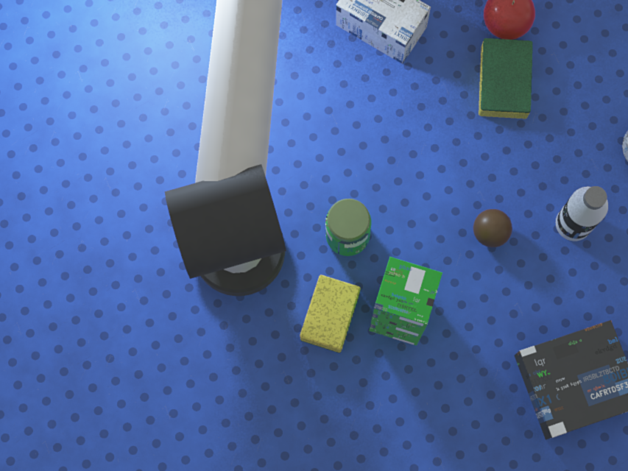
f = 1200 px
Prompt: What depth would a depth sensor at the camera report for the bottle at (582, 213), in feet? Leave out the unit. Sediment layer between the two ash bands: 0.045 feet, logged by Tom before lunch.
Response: 5.4

